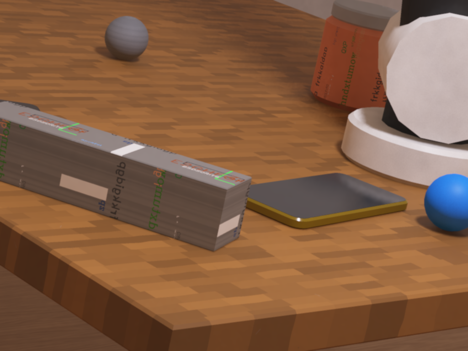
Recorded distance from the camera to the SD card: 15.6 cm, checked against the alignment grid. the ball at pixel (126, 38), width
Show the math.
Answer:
Depth ≈ 152.1 cm
Edges: (107, 47), (146, 28)
Apparent size = sqrt((146 - 107)^2 + (47 - 28)^2) = 43 px
Focal length ≈ 1570 px
True size = depth * apparent size / focal length = 152.1 * 43 / 1570 = 4.2 cm
